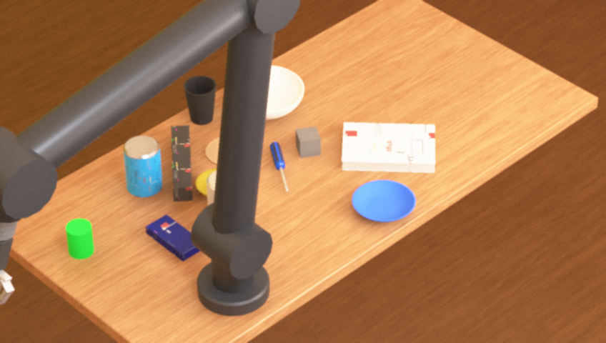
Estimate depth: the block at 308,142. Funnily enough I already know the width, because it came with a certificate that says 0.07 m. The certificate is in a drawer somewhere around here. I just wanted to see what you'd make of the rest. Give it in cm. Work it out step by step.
True size = 7.0 cm, as given
Edge pixels: (296, 143), (320, 140)
Size in pixels = √((320 − 296)² + (143 − 140)²) = 24 px
Focal length ≈ 1800 px
Depth = focal length × true size / size in pixels = 1800 × 7.0 / 24 = 525.0 cm
